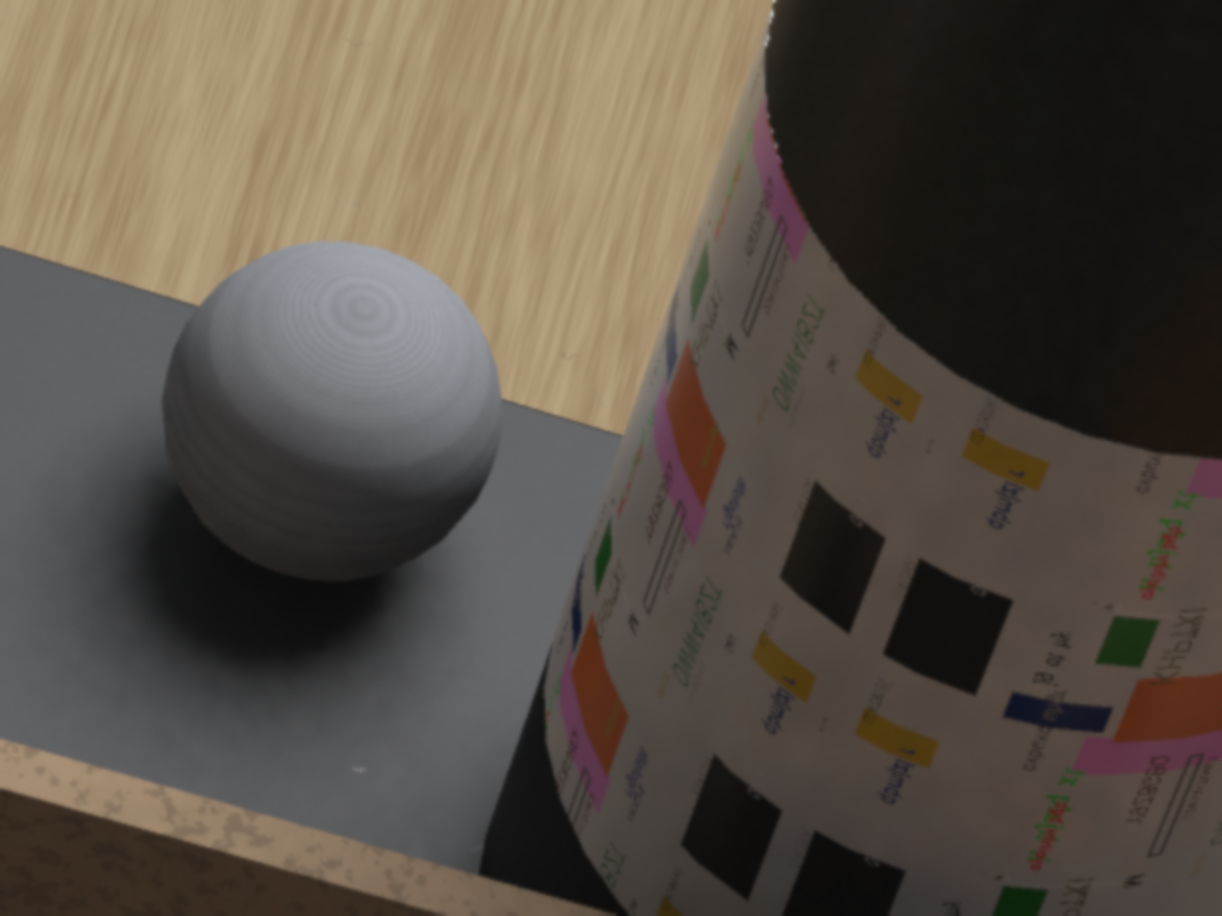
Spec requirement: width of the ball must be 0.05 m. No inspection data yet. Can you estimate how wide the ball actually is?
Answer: 0.04 m
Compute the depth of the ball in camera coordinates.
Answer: 1.3 m
